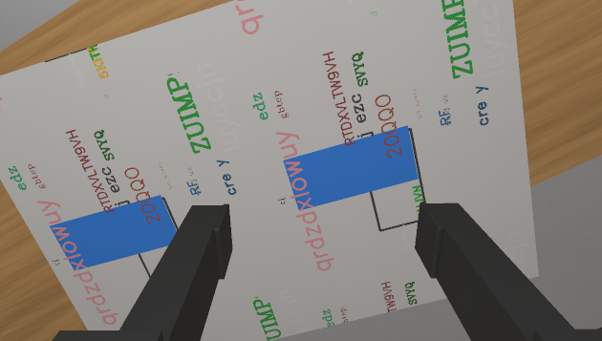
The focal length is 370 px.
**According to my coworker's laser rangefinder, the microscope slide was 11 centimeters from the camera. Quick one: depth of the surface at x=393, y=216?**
about 22.6 centimeters

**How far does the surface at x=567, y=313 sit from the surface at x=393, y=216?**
about 14.4 centimeters

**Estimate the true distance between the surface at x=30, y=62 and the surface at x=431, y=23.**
about 21.1 centimeters

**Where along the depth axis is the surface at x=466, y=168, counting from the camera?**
about 21.7 centimeters

